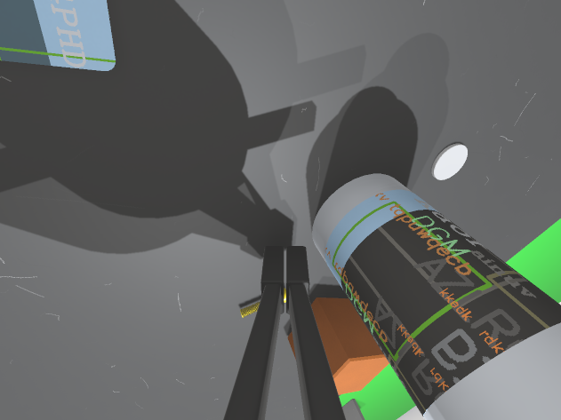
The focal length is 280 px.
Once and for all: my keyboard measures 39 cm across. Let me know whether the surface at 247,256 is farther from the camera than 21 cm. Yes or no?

no

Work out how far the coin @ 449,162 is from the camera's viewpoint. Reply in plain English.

14 cm from the camera.

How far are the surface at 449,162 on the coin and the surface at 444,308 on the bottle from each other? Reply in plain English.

The distance is about 9 cm.

